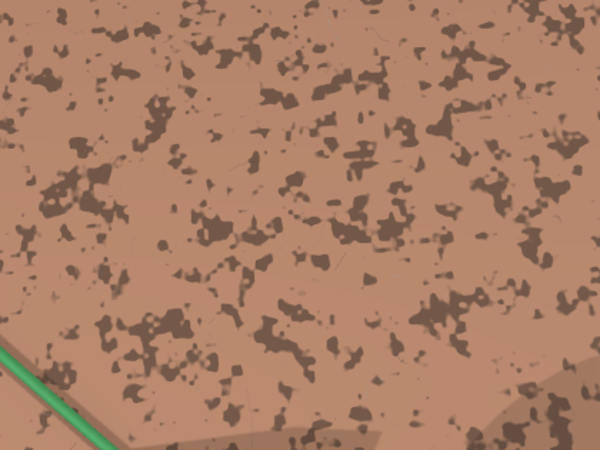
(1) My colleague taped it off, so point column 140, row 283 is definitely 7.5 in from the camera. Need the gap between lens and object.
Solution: 7.5 in.
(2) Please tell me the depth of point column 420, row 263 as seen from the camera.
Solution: 7.5 in.
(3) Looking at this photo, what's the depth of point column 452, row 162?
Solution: 7.8 in.
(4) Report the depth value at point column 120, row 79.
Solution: 8 in.
